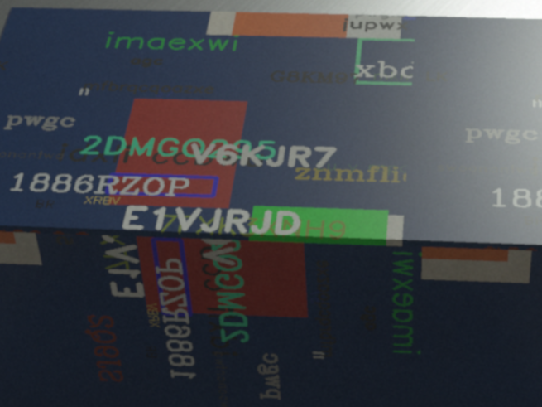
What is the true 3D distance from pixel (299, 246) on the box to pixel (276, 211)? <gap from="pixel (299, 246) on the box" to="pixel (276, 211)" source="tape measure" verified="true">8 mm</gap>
8 mm
